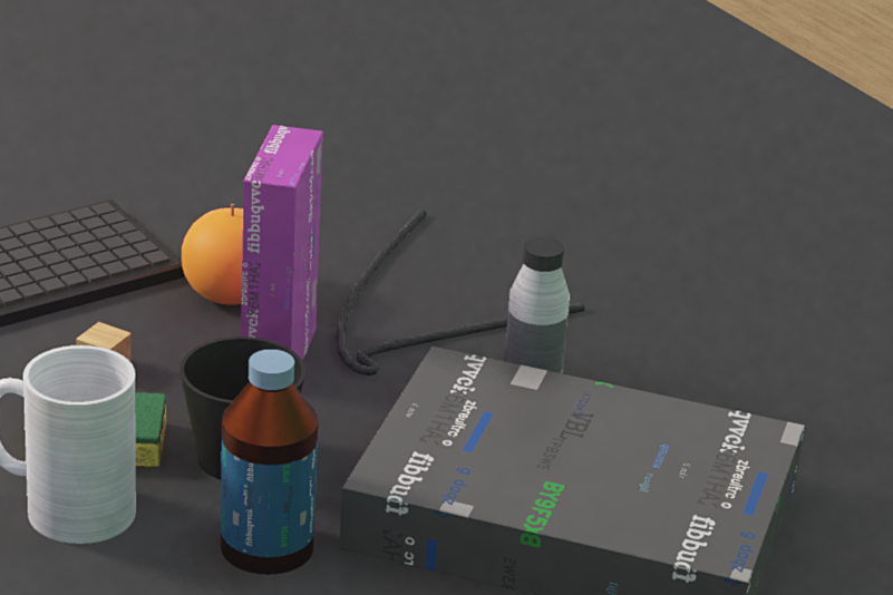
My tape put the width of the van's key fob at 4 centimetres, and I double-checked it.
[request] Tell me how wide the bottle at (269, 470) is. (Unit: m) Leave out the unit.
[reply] 0.06
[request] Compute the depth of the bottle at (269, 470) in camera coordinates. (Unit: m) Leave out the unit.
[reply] 1.66
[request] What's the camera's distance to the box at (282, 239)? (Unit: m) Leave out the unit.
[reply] 1.84
